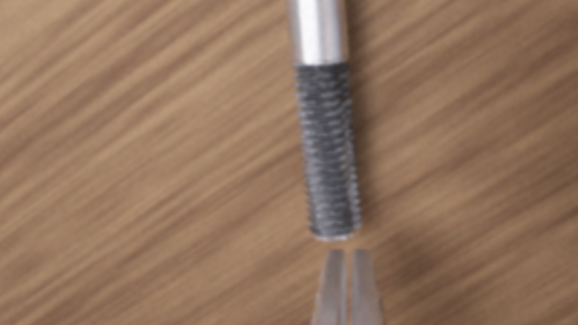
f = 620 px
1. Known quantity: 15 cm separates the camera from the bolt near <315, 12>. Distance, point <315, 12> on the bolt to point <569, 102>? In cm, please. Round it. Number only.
8
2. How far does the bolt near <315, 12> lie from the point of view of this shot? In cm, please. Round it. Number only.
15
